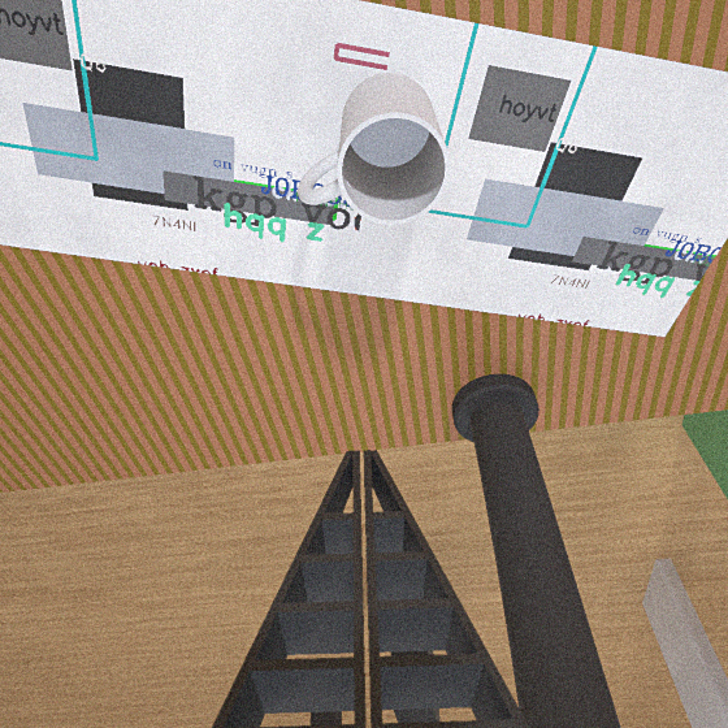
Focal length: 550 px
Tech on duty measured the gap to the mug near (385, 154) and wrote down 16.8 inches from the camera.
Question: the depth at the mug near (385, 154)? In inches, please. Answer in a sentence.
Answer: The distance from the camera to the mug near (385, 154) is 16.8 inches.

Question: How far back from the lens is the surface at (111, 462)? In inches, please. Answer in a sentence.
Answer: The camera sees the surface at (111, 462) at a depth of 26.1 inches.

